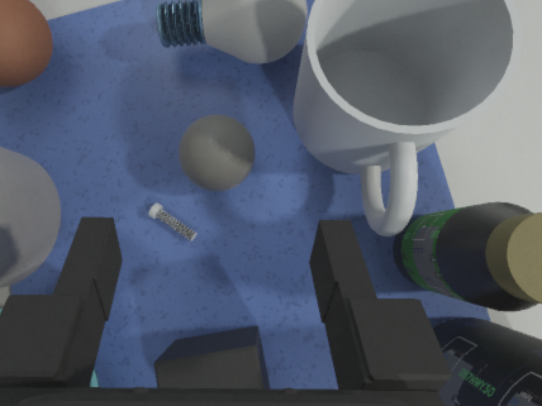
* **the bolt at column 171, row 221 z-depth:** 23.5 cm
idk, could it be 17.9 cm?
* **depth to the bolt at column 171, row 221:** 23.5 cm
